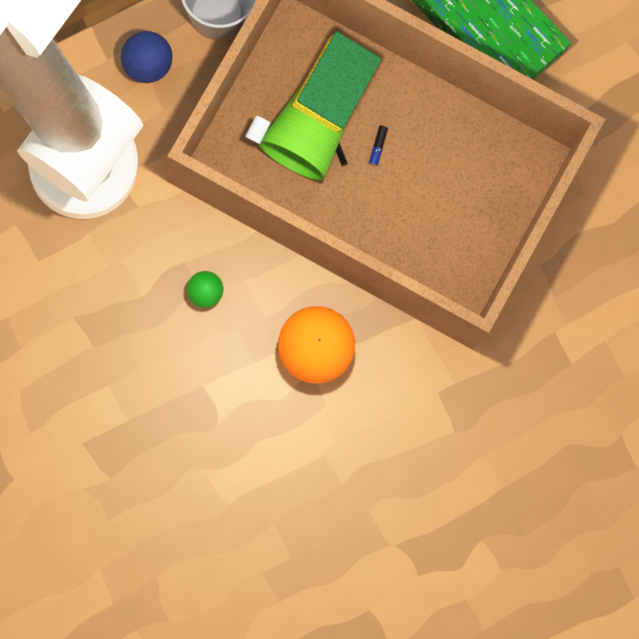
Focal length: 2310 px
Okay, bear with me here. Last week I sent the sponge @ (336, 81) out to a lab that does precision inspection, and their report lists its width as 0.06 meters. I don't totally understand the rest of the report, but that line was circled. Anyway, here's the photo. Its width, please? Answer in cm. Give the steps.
Physical span = 6.0 cm, as given
So the width is 6.0 cm.
